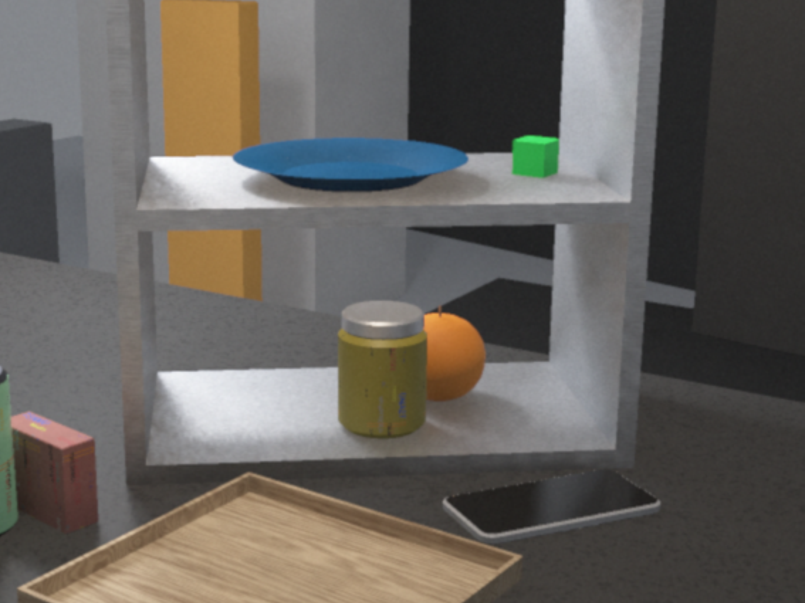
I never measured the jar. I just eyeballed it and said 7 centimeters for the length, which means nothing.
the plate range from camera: 120.4 centimeters
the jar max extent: 11.6 centimeters
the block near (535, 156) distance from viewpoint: 115.7 centimeters
